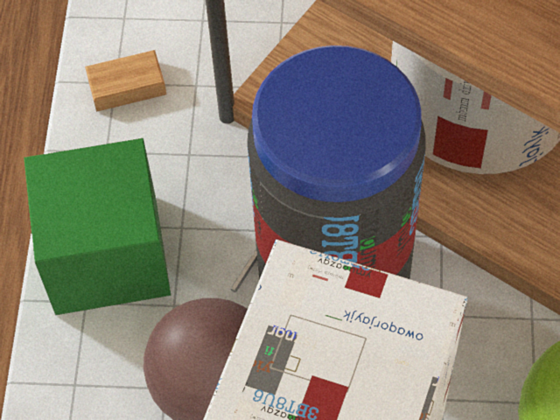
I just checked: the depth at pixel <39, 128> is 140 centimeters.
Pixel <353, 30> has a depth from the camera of 68.7 centimeters.
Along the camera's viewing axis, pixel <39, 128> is 140 centimeters out.
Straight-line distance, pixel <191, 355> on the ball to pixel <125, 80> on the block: 17.4 centimeters.
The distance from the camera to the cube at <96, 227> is 59 centimeters.
